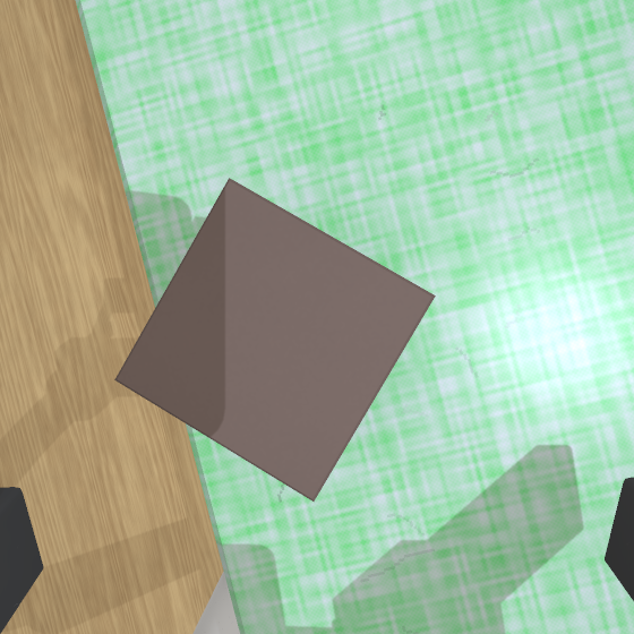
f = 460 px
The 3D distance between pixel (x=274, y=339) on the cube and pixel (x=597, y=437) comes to 76 millimeters.
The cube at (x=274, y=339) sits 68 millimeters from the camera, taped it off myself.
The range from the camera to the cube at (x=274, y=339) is 68 millimeters.
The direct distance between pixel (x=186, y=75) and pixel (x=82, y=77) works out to 1115 millimeters.
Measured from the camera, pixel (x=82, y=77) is 999 millimeters away.
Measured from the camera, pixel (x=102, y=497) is 998 millimeters away.
